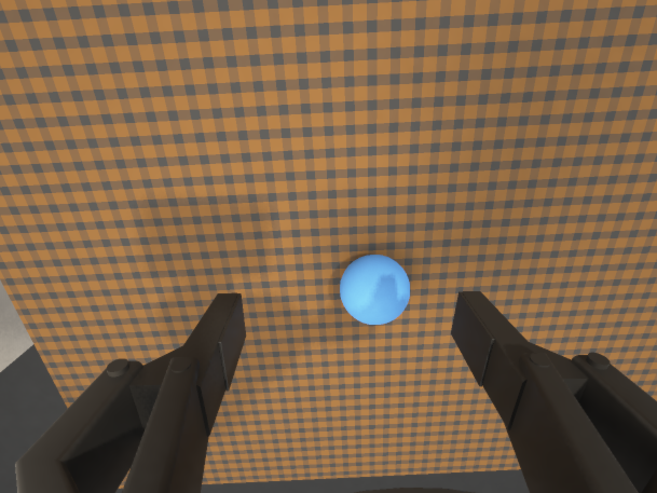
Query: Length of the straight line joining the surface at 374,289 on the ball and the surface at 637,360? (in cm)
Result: 23.7cm
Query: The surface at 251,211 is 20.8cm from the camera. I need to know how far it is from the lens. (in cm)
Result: 20.8cm
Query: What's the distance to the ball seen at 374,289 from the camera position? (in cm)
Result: 18.5cm
